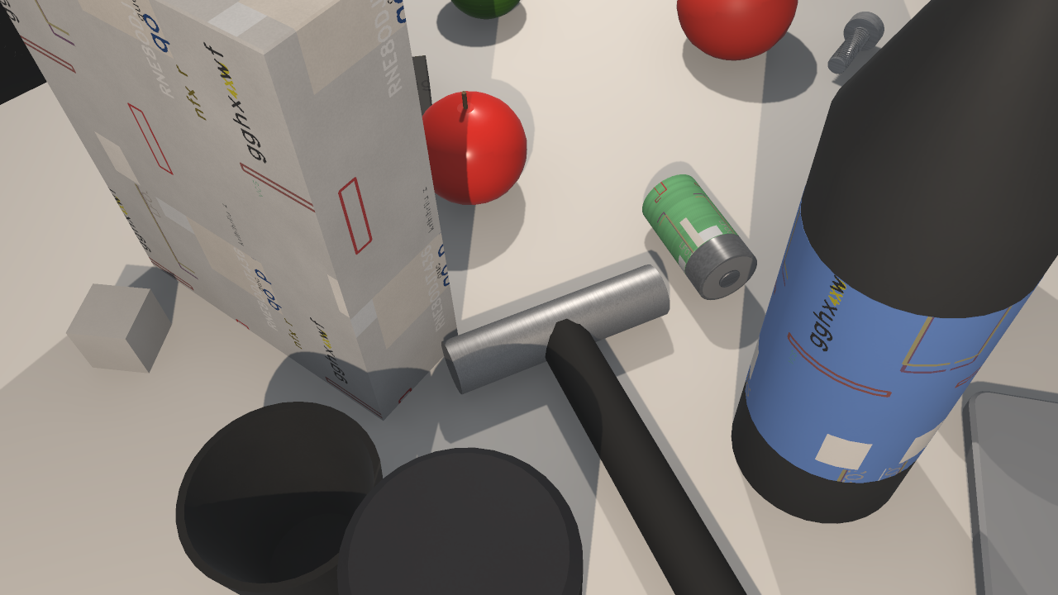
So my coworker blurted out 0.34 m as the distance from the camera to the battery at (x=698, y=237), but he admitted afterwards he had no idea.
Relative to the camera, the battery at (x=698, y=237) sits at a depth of 0.44 m.
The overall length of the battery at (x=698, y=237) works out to 0.07 m.
